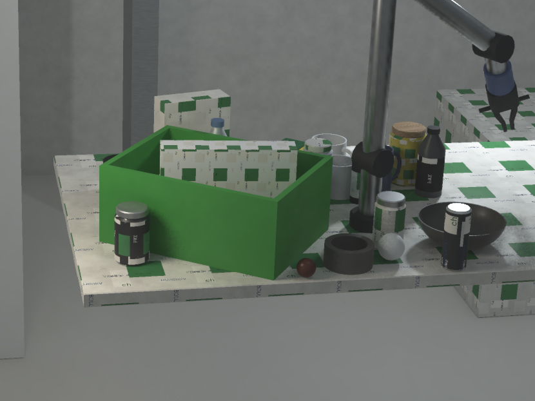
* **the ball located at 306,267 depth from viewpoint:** 9.4 feet
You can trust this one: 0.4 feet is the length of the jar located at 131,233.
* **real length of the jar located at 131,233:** 0.4 feet
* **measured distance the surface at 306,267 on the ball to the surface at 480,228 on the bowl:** 1.5 feet
